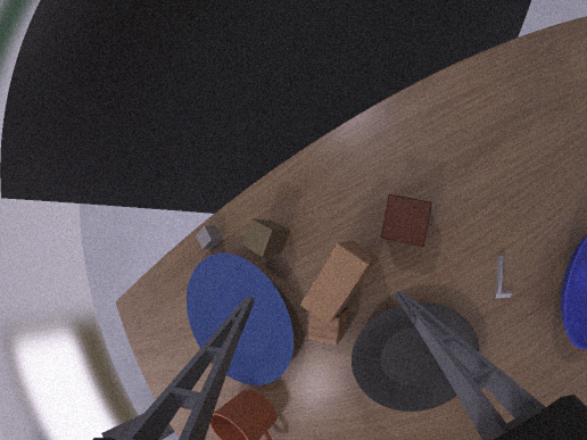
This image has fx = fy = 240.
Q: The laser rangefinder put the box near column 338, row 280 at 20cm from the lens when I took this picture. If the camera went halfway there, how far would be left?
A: 10cm
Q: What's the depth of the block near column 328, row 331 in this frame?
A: 23cm
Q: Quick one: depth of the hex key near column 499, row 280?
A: 17.4cm
